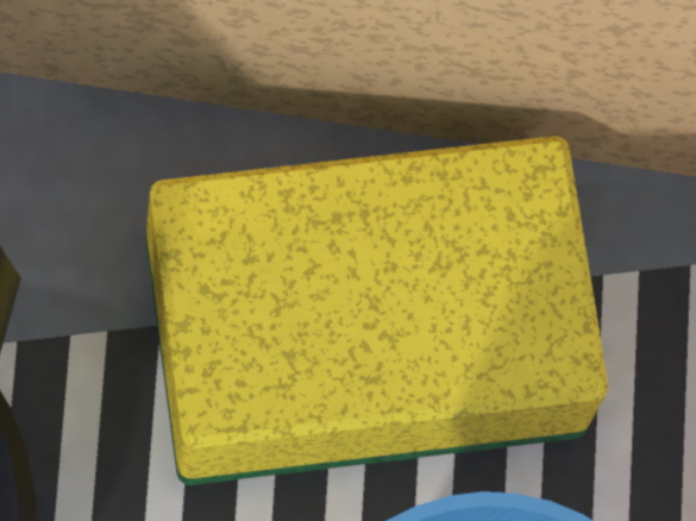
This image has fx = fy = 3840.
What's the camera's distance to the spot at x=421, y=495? 894 mm
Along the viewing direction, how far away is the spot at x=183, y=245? 864 mm
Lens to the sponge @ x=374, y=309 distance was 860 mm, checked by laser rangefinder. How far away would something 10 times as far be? 8600 mm
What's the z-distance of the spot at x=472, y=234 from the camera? 867 mm
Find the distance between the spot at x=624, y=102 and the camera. 874 mm
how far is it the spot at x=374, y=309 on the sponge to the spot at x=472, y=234 29 mm
